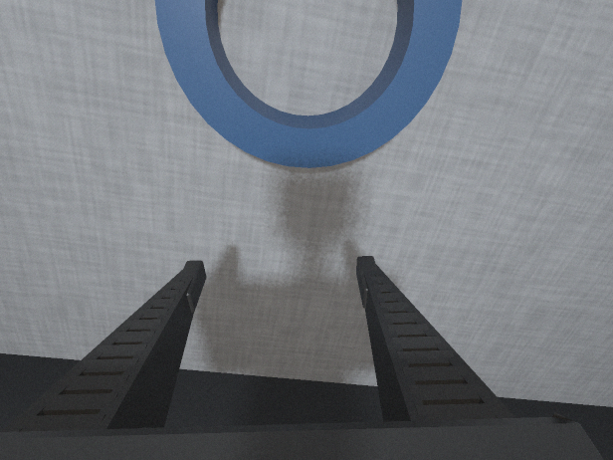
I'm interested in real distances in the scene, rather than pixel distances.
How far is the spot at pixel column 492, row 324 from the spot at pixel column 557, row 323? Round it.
It's about 5 cm.
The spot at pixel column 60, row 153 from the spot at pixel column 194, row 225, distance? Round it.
Approximately 7 cm.
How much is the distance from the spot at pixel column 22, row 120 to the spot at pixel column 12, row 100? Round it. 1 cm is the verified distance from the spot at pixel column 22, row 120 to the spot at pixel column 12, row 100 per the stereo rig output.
Straight line: 1 cm.
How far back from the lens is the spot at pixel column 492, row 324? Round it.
The depth is 26 cm.
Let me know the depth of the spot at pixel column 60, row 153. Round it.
Depth: 19 cm.
